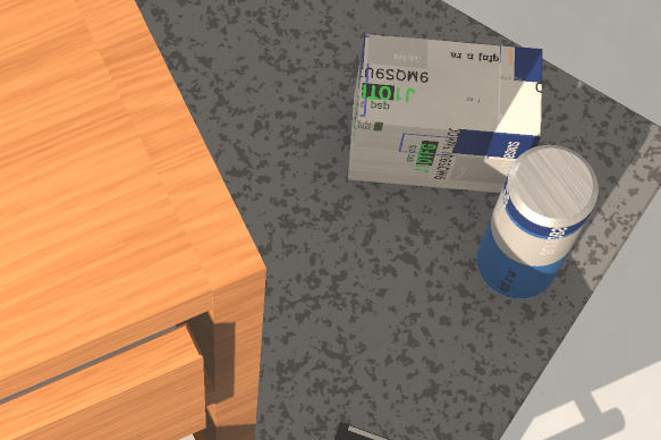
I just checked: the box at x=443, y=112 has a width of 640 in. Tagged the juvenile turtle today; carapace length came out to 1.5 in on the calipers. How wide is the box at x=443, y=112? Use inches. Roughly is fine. 640 in can't be right. It looks like about 5 in.
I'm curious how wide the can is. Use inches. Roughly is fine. 2 in.
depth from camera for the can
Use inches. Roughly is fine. 37 in.
